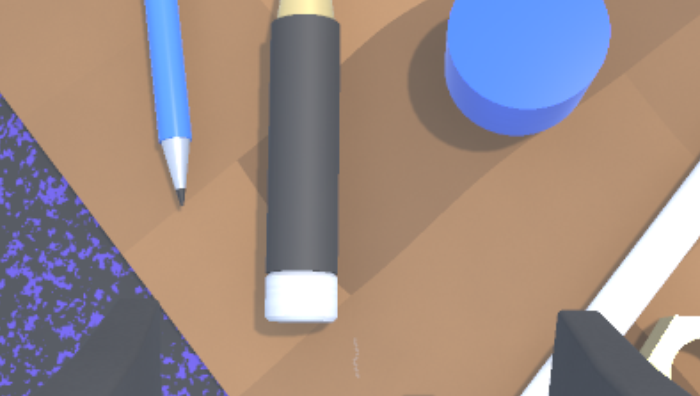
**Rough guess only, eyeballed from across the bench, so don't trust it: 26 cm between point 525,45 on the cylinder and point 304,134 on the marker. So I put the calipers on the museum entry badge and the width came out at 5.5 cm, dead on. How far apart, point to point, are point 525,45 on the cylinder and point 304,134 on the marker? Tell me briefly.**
About 5.4 cm apart.

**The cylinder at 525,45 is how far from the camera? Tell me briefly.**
Roughly 21.3 cm.

